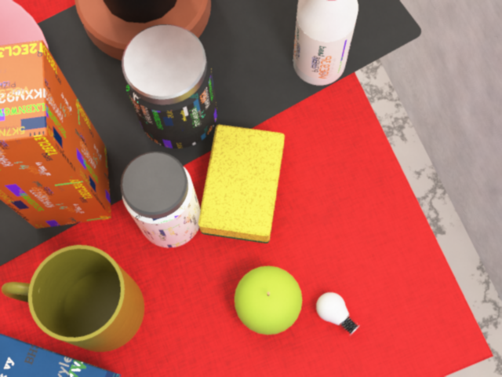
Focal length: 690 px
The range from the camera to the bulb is 62 centimetres.
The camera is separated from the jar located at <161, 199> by 56.3 centimetres.
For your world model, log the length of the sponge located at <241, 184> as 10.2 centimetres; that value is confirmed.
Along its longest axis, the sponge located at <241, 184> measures 10.2 centimetres.
